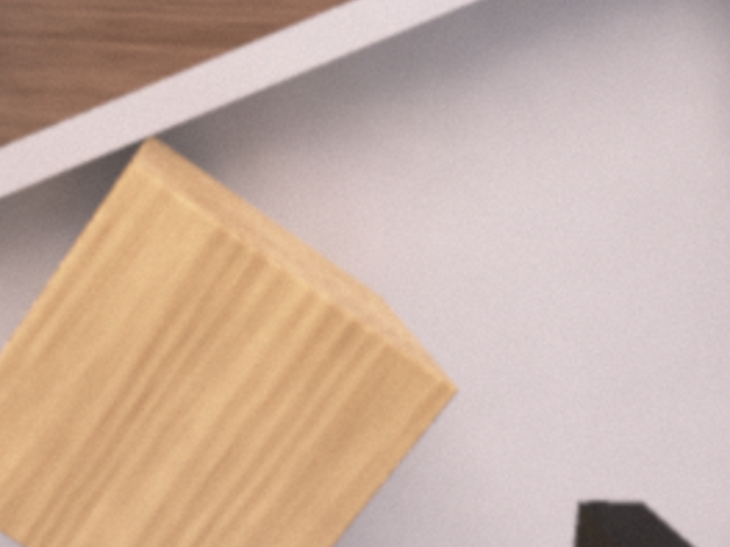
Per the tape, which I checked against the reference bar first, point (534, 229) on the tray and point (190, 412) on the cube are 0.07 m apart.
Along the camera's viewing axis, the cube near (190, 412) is 0.1 m out.
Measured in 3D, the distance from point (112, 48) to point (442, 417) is 0.08 m.
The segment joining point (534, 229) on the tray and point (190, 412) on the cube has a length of 0.07 m.
